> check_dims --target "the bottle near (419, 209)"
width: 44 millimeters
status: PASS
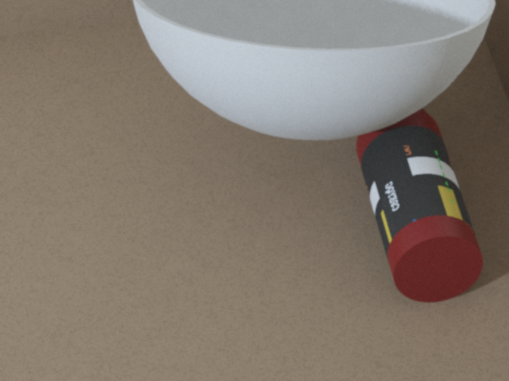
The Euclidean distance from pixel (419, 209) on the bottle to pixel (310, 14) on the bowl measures 157 millimeters.
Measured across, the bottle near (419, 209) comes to 44 millimeters.
